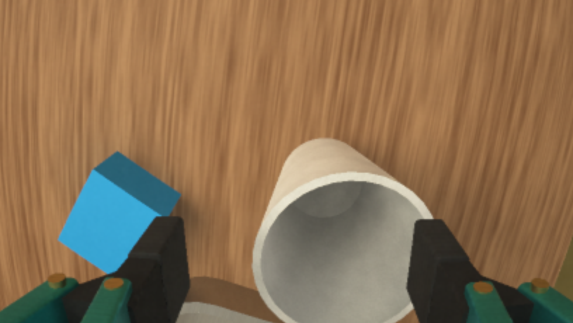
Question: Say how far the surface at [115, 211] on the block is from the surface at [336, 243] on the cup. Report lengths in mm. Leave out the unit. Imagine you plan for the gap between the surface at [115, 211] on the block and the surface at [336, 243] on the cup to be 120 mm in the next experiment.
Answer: 115

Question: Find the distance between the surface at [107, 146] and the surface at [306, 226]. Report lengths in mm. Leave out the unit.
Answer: 123

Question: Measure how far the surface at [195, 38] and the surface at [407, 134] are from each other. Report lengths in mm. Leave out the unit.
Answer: 128

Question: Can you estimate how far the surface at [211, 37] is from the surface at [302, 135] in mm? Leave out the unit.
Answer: 73

